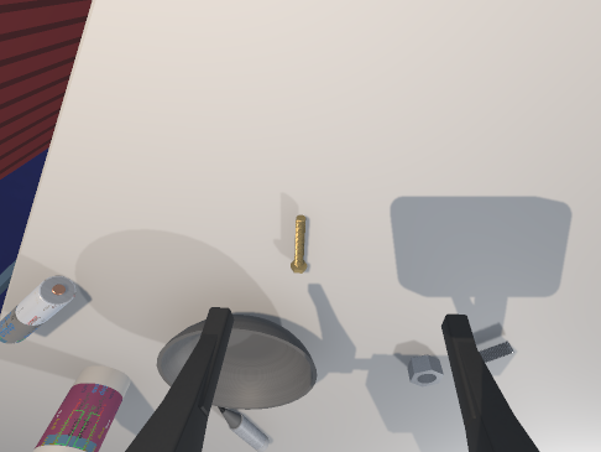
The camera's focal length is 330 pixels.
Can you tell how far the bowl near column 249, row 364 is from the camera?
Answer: 30.2 cm
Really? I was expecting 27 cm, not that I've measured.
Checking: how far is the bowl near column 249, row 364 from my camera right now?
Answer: 30.2 cm
